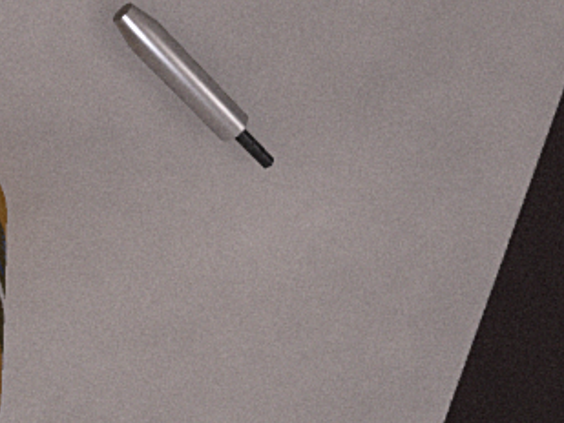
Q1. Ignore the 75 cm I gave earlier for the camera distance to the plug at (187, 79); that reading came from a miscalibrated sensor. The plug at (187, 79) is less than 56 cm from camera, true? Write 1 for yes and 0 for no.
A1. 1

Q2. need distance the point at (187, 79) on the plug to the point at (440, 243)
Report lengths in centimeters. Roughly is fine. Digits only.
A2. 9

